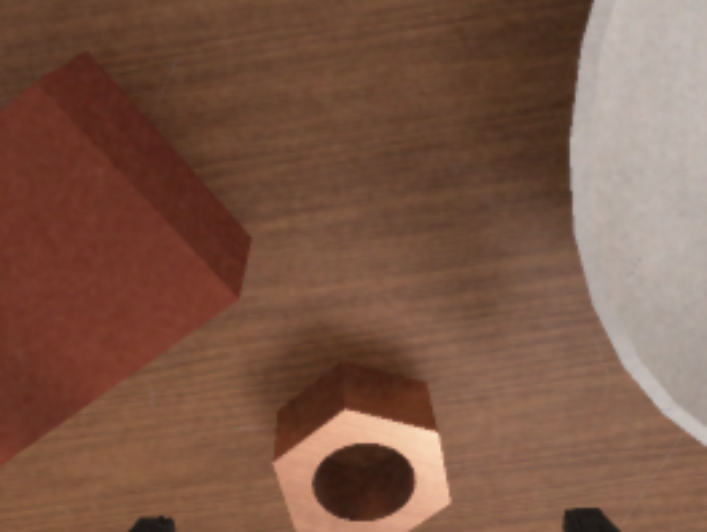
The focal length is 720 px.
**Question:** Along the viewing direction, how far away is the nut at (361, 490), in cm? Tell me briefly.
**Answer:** The nut at (361, 490) sits about 18.2 centimeters away.

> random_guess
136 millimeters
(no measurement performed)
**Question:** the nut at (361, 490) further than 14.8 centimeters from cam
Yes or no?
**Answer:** yes

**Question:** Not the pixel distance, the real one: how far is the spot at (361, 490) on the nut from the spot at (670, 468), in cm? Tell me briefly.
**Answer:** About 8.7 centimeters.

